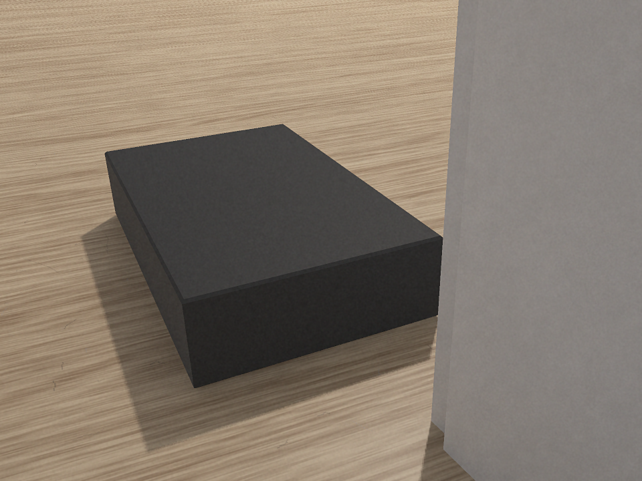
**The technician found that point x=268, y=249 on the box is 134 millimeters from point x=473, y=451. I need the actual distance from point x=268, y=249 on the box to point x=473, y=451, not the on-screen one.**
134 millimeters

